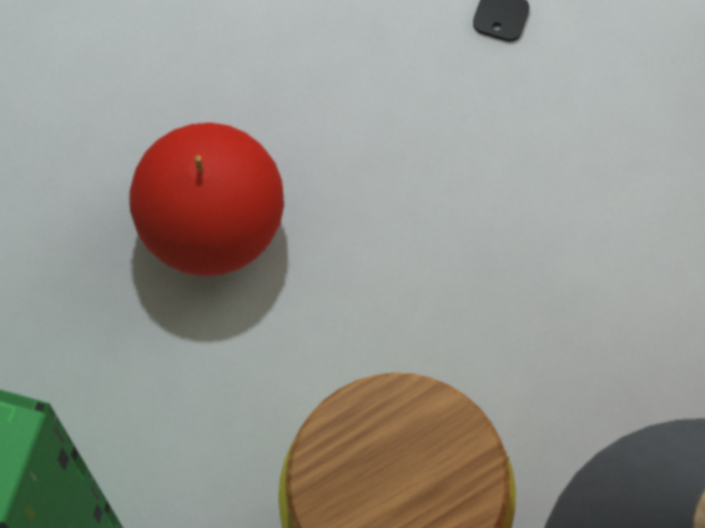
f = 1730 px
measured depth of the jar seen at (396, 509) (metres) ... 0.572
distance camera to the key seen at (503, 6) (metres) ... 0.751
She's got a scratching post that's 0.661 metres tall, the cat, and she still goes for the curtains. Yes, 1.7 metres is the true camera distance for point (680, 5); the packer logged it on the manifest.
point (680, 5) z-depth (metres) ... 1.7
